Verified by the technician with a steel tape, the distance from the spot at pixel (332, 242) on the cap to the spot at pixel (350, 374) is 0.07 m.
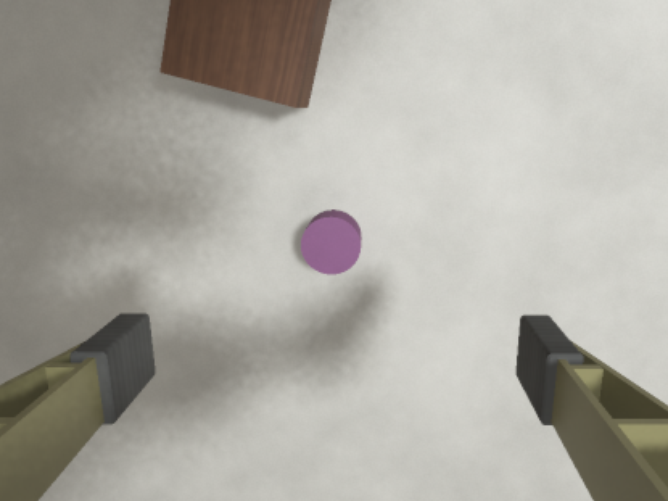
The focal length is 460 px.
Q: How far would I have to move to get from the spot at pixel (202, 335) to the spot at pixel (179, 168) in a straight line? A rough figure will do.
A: About 0.08 m.
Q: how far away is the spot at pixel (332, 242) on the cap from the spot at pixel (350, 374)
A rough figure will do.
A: 0.07 m.
